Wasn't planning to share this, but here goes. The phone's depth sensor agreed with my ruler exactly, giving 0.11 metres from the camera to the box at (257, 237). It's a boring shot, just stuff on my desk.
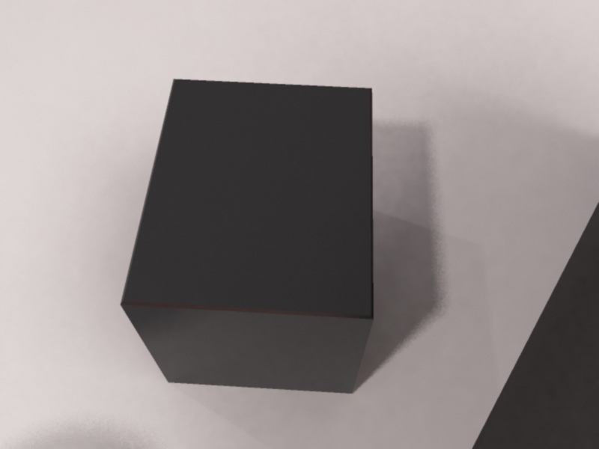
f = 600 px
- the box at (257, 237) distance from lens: 0.11 metres
